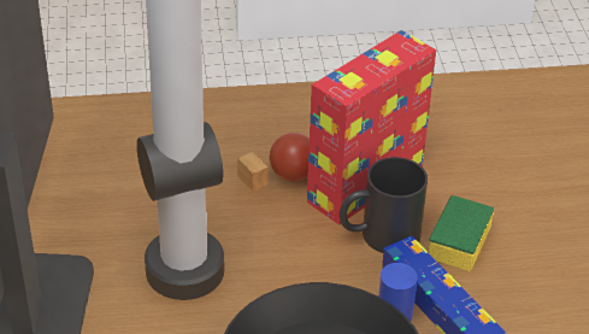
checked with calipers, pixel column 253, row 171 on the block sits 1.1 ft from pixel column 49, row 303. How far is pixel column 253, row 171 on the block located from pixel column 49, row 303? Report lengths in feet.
1.1

